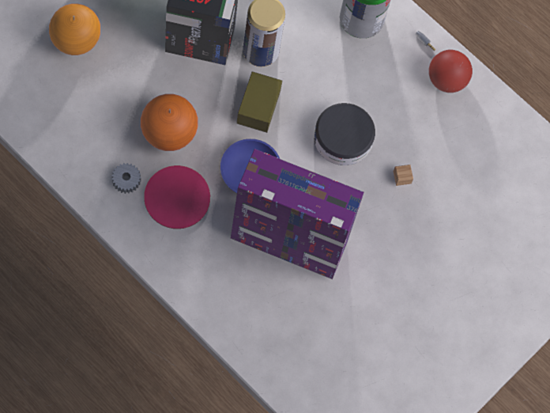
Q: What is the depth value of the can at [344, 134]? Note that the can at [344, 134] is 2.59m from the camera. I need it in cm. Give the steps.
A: Distance ≈ 259.0 cm (given)
Answer: 259.0 cm
